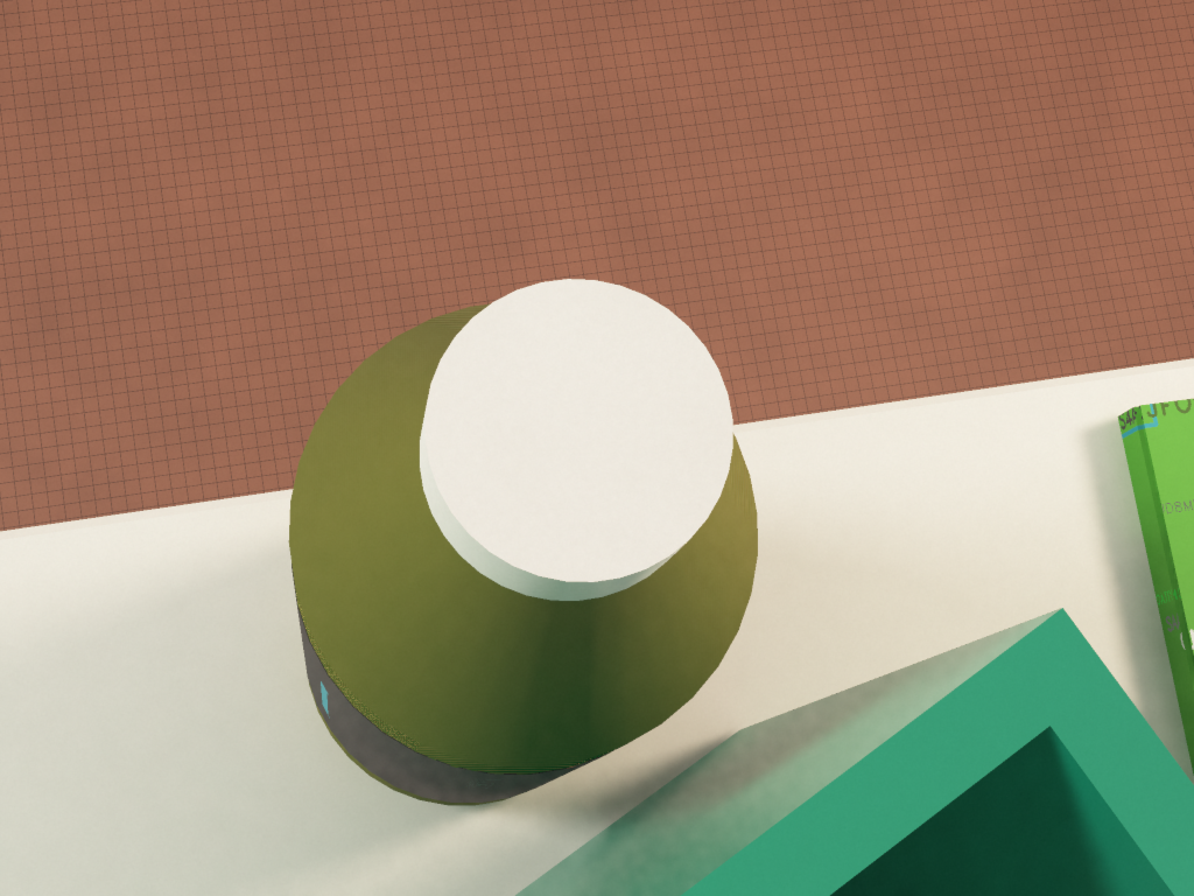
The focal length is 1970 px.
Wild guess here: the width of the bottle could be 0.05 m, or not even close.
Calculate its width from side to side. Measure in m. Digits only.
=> 0.057
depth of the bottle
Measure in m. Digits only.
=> 0.188
